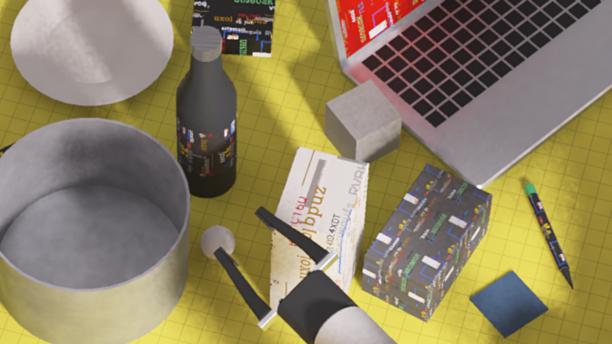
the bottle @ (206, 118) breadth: 0.06 meters
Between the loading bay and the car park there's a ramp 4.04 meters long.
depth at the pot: 2.7 meters
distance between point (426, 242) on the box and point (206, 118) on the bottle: 0.25 meters
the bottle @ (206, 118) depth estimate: 2.61 meters
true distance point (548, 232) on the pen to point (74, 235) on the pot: 0.47 meters
